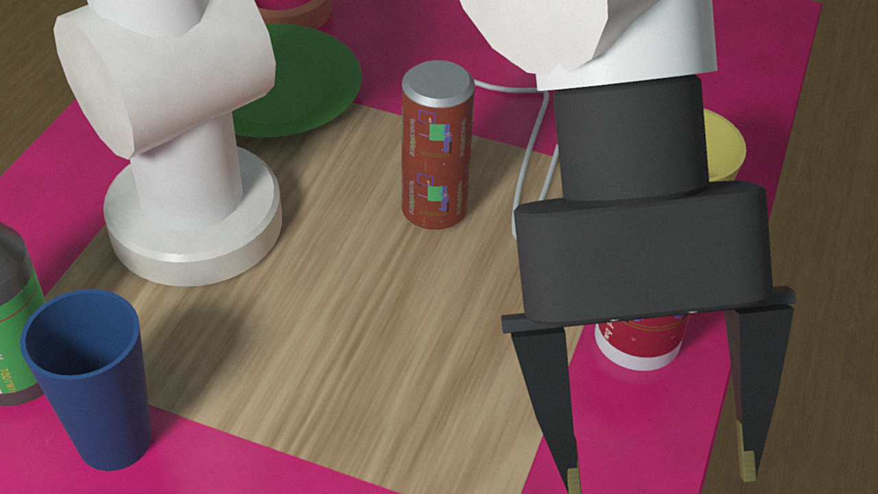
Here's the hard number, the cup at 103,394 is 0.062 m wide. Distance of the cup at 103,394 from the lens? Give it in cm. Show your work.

Real span = 6.2 cm (from the question)
Opposite edges: (51, 405), (142, 353)
Span in pixels = sqrt((142 - 51)^2 + (405 - 353)^2) = 105 px
Focal length: about 1120 px
Depth = focal length * real span / span in pixels = 1120 * 6.2 / 105 = 66.1 cm
